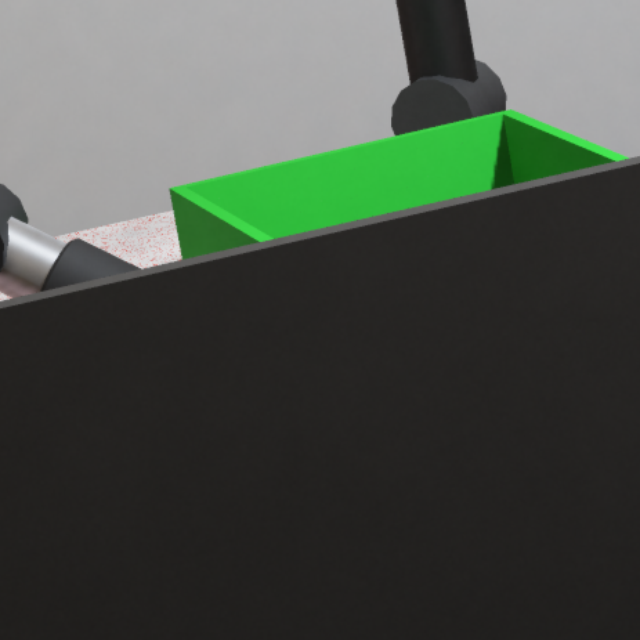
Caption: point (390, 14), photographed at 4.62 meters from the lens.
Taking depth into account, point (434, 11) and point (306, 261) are 0.83 meters apart.
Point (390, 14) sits 4.62 meters from the camera.
